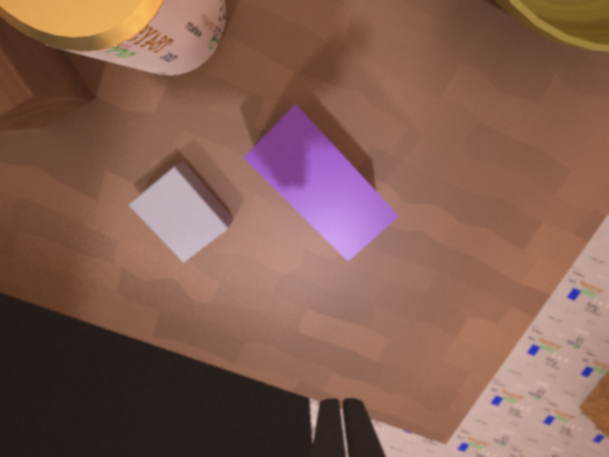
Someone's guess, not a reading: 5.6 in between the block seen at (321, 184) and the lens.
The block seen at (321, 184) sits 8 in from the camera.
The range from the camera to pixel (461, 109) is 9.8 in.
